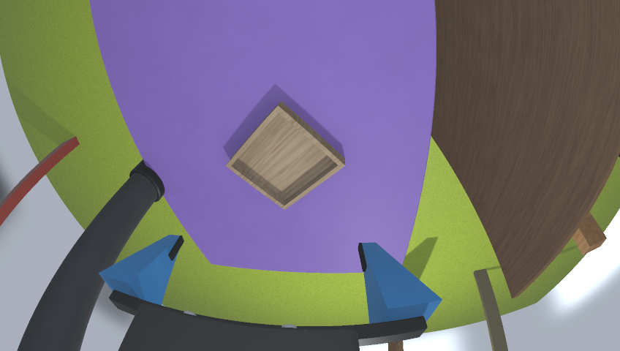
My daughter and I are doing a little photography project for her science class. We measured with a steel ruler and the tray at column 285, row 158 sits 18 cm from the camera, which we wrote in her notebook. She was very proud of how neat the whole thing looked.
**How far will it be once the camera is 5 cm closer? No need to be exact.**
13 cm

